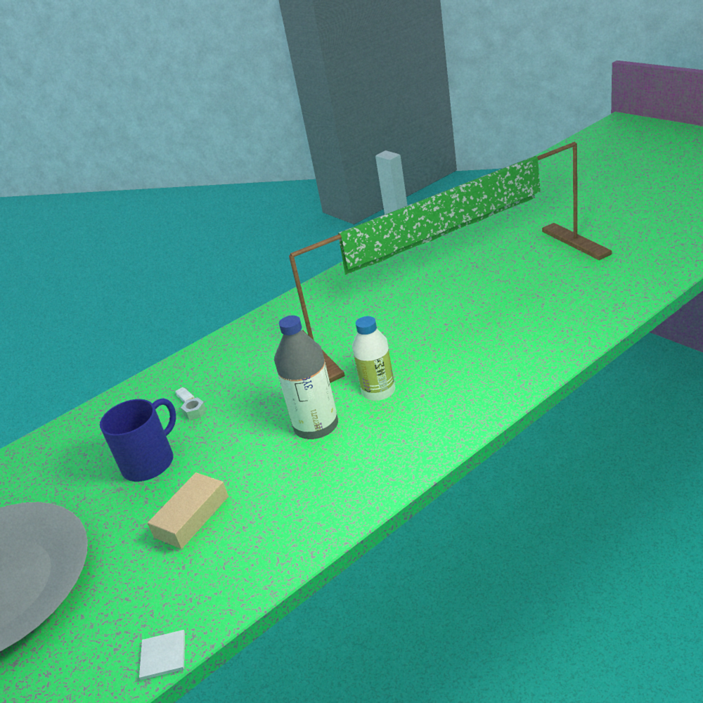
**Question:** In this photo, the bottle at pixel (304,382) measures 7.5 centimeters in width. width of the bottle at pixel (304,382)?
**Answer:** 7.5 centimeters

